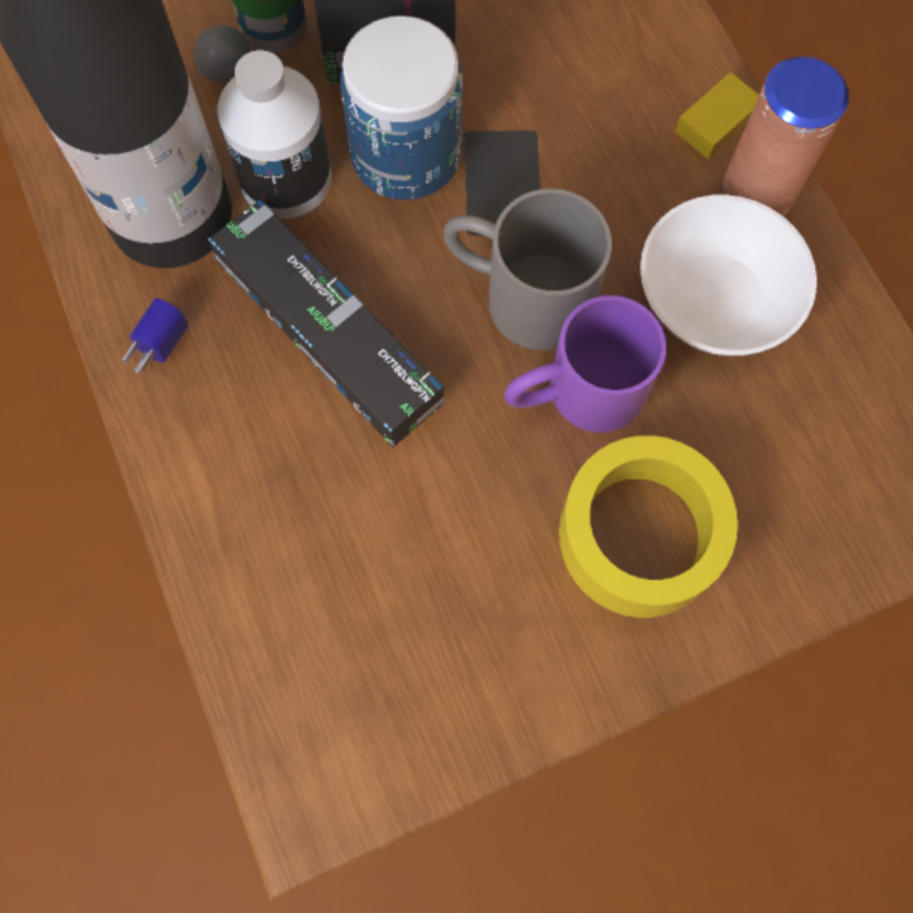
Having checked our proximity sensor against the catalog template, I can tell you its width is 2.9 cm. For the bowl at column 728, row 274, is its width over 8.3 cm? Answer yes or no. Yes.
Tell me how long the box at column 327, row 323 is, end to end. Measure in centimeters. Roughly 19.1 cm.
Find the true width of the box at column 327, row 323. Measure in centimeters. Roughly 5 cm.
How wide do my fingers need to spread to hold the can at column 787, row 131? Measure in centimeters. Roughly 5 cm.
